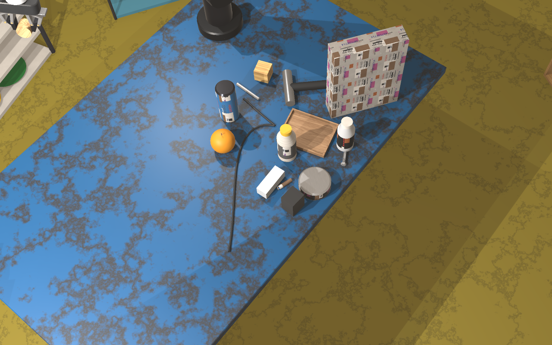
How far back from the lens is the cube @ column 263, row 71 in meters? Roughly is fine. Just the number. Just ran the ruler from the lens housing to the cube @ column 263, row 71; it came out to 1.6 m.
1.6

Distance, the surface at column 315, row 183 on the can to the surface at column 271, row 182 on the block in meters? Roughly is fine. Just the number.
0.1

